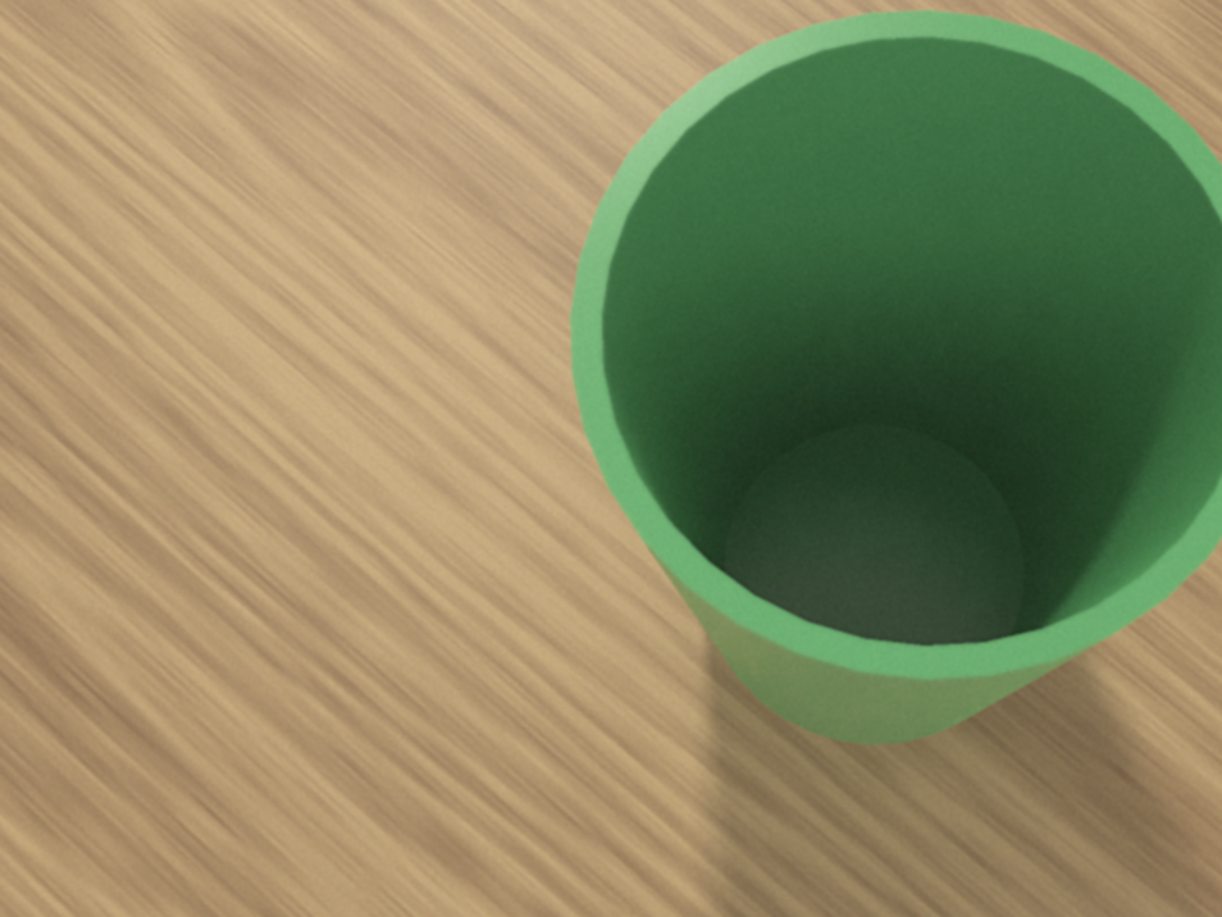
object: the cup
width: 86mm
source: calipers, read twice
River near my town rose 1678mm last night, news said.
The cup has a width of 86mm.
